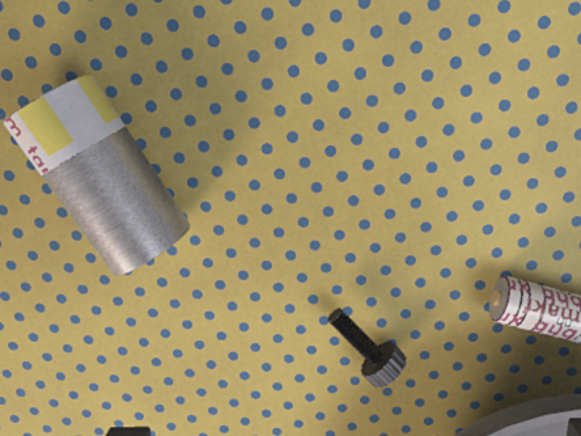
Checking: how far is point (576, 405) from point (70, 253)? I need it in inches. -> Close to 6.2 inches.
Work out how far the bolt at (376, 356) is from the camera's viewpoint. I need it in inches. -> Around 7.2 inches.
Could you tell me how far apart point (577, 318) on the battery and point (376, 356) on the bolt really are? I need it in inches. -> About 2.4 inches.
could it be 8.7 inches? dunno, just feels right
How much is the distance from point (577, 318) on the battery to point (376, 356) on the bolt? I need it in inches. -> About 2.4 inches.
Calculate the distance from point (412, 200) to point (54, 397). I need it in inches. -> About 5.6 inches, straight-line.
